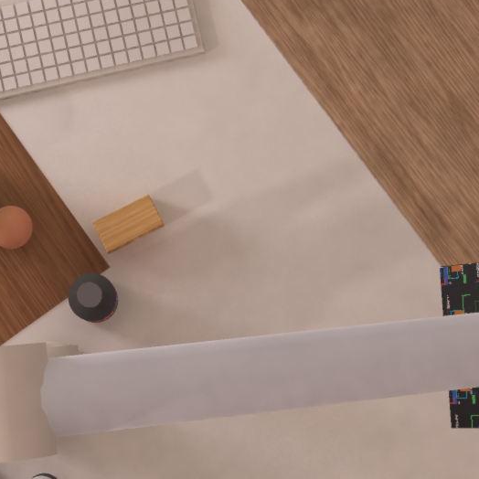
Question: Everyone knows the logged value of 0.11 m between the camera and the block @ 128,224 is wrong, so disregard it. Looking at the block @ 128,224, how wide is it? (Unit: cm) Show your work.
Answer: Depth ≈ 239.0 cm
Opposite edges: (120, 209), (136, 240)
Size in the image = √((136 − 120)² + (240 − 209)²) = 35 px
Focal length ≈ 1830 px
Actual size = depth × size in the image ÷ focal length = 239.0 × 35 ÷ 1830 = 4.6 cm
